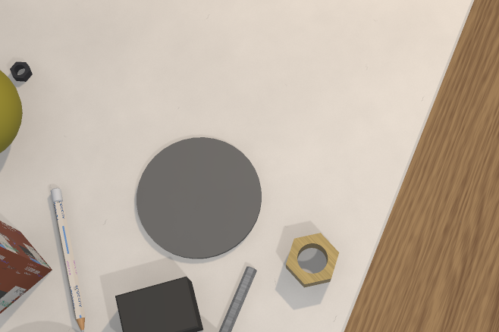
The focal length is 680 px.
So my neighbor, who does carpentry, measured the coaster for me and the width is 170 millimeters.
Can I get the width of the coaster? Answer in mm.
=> 170 millimeters.
